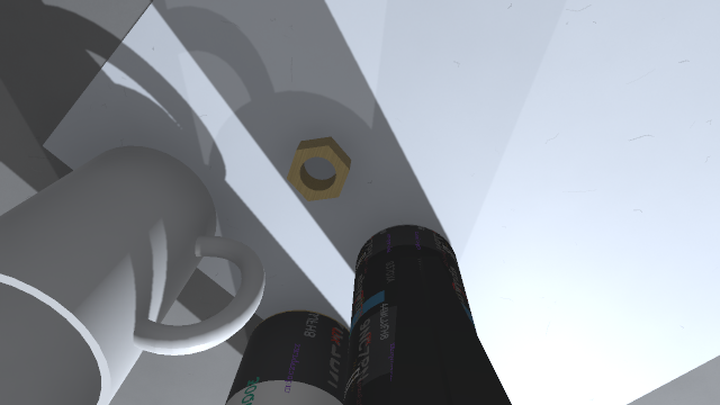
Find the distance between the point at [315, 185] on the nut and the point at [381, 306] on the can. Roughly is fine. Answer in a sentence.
From the point at [315, 185] on the nut to the point at [381, 306] on the can it is 7 cm.
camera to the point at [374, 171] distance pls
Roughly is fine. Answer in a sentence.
The range from the camera to the point at [374, 171] is 23 cm.
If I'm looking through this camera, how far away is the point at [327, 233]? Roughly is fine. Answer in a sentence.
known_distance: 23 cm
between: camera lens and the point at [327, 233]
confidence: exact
The camera sees the point at [327, 233] at a depth of 23 cm.
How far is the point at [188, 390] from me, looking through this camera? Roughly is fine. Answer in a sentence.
The camera is separated from the point at [188, 390] by 28 cm.
